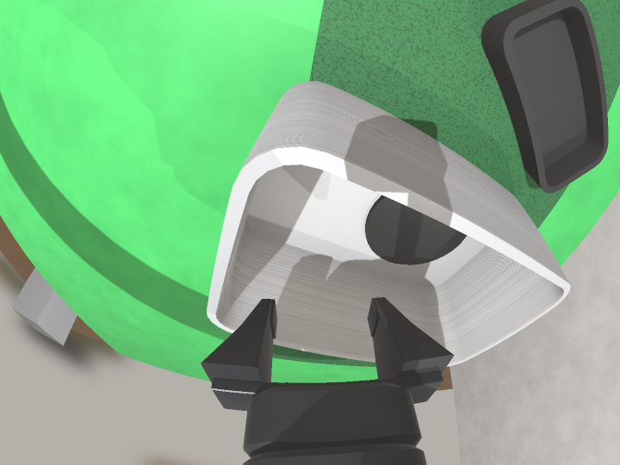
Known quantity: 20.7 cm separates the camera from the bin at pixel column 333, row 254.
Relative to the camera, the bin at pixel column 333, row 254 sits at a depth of 20.7 cm.
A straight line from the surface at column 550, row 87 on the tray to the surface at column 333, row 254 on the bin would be 19.7 cm long.
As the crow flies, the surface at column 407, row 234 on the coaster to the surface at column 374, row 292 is 5.4 cm.
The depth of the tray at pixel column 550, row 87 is 9.6 cm.
